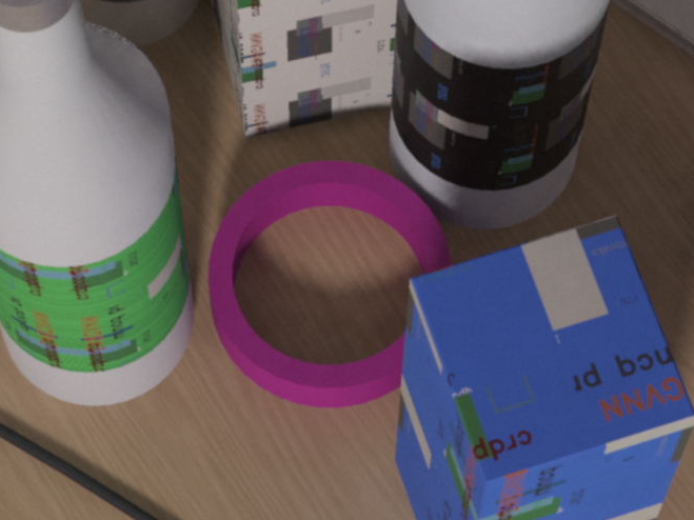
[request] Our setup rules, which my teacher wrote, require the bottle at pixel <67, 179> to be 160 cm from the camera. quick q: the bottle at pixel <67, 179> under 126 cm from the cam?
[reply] yes
